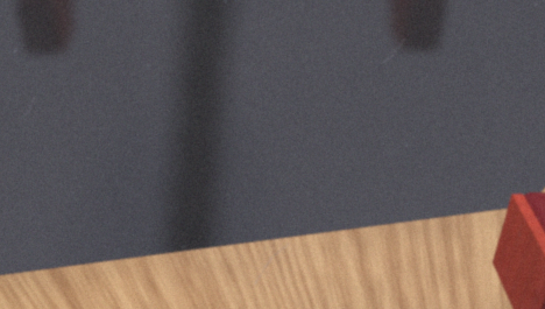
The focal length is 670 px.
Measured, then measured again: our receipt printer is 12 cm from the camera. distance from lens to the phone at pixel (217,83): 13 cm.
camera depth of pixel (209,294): 18 cm.
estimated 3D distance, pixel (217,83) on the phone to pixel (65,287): 8 cm.
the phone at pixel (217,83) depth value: 13 cm.
